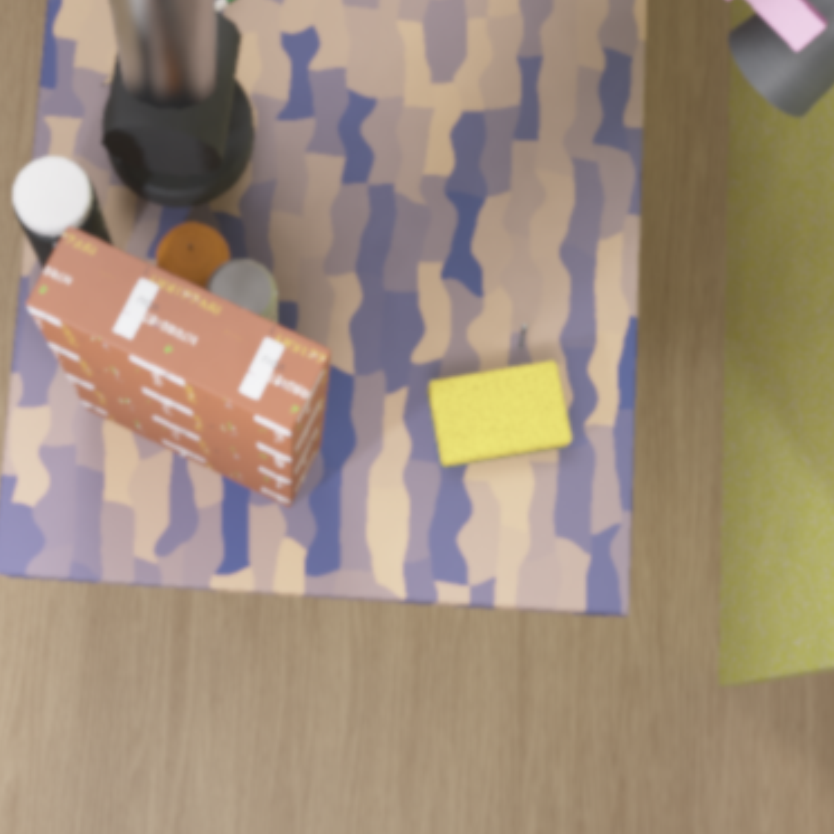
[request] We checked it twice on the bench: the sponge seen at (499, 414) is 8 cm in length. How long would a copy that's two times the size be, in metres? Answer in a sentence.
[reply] It works out to 0.16 metres.
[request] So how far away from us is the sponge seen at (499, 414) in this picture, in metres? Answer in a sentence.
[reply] The range from the camera to the sponge seen at (499, 414) is 0.953 metres.
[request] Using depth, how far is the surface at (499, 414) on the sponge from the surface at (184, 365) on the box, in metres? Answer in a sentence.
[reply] The Euclidean distance from the surface at (499, 414) on the sponge to the surface at (184, 365) on the box measures 0.276 metres.
